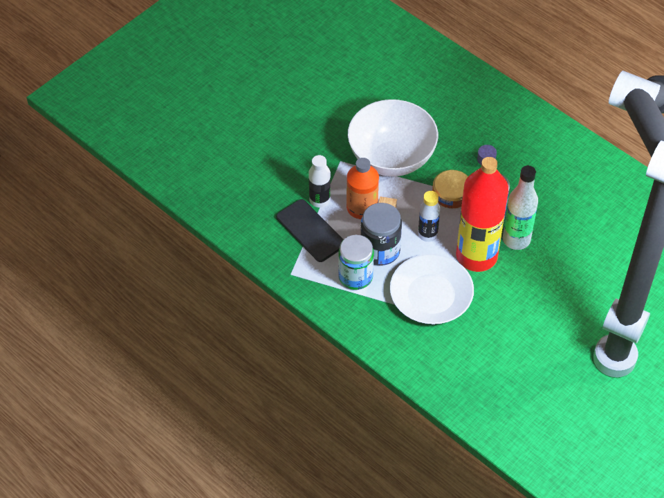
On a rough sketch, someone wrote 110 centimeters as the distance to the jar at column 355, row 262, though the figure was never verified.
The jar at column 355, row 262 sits 289 centimeters from the camera.
